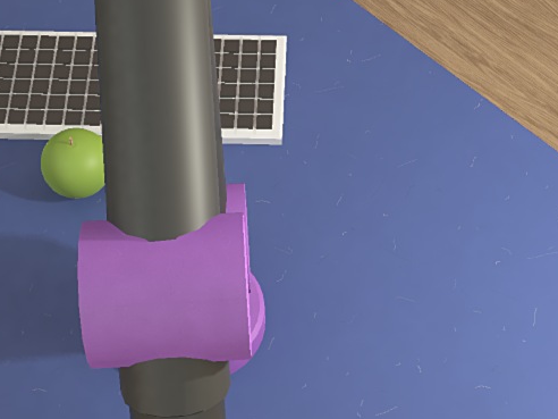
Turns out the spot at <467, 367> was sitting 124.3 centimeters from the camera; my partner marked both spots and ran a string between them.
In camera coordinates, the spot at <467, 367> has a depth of 124.3 centimeters.
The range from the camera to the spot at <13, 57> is 142.1 centimeters.
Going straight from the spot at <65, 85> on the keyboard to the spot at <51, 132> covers 5.6 centimeters.
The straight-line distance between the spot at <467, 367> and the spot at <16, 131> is 50 centimeters.
